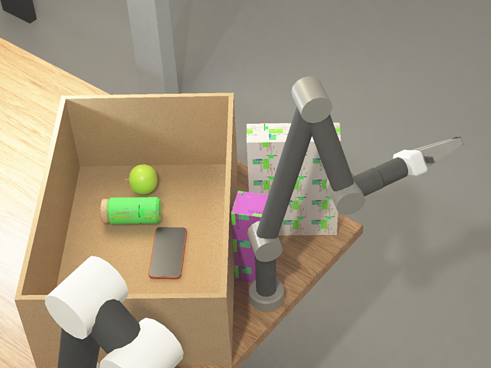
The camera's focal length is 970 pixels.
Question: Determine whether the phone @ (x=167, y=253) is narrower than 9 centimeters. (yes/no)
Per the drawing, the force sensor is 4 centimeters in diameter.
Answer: yes

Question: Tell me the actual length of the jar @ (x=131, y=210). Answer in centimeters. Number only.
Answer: 14

